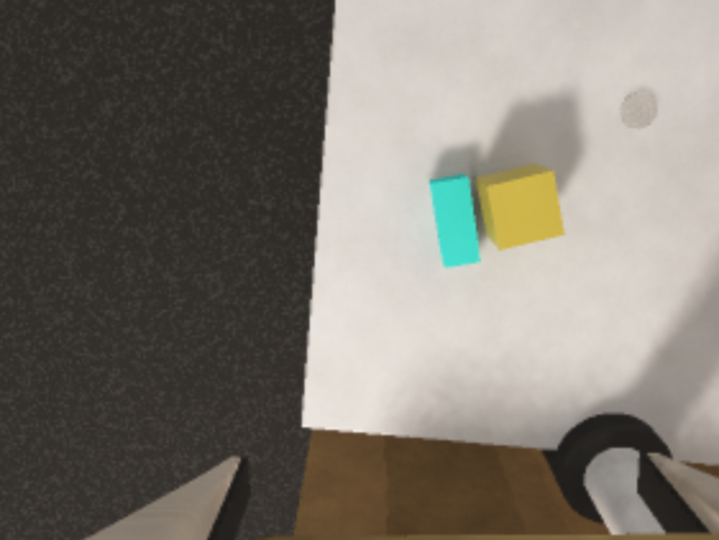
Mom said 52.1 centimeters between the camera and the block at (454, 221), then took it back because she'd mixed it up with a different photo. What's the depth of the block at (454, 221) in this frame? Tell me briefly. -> Roughly 41.9 centimeters.
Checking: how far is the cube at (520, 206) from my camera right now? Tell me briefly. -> About 39.1 centimeters from the camera.
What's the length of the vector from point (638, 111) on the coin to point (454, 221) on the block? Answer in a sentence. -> I'd say 15.1 centimeters.
